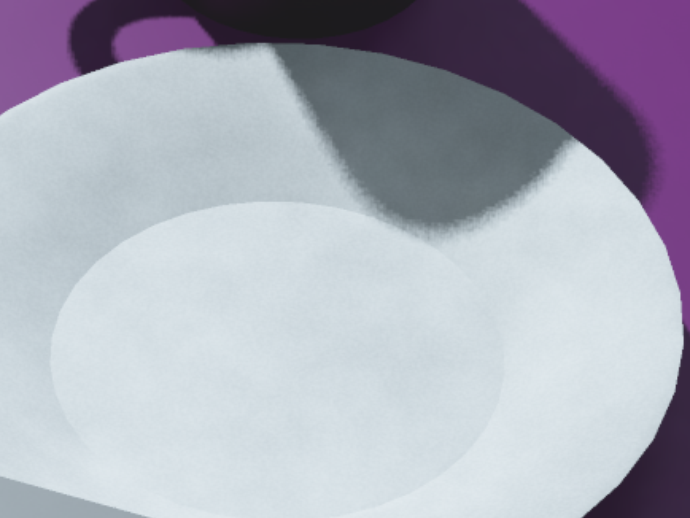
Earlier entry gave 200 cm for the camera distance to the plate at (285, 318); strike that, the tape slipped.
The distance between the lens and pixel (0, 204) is 107.7 cm.
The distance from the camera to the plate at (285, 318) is 106.7 cm.
